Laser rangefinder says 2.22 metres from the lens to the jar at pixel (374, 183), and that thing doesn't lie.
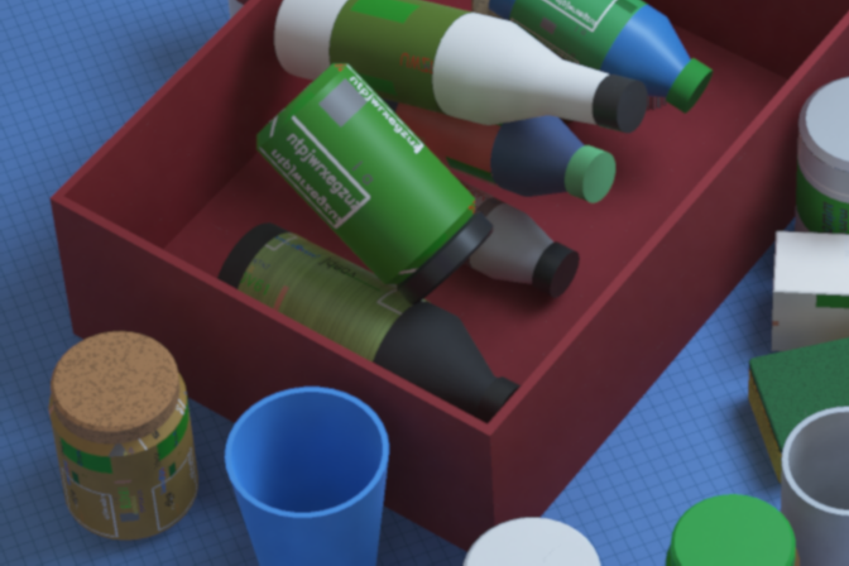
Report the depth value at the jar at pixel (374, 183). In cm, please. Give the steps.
Distance ≈ 222.0 cm (your figure)
No estimate is needed, so the answer is 222.0 cm.
